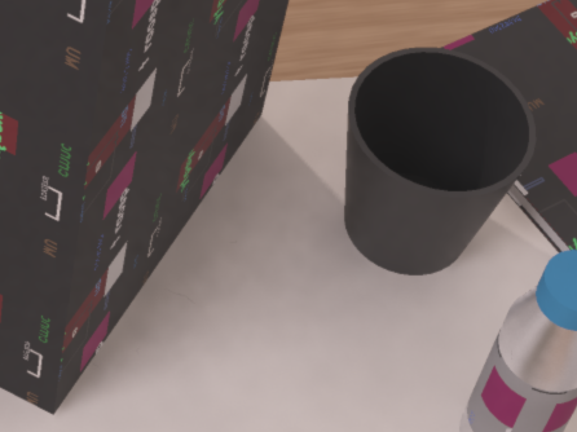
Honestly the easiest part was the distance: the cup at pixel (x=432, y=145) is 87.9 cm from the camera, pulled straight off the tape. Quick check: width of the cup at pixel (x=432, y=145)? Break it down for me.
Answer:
Distance = 87.9 cm, as given
Endpoints: (347, 158), (527, 164)
Apparent span = sqrt((527 - 347)^2 + (164 - 158)^2) = 180 px
Focal length ≈ 2010 px
True span = distance * apparent span / focal length = 87.9 * 180 / 2010 = 7.9 cm
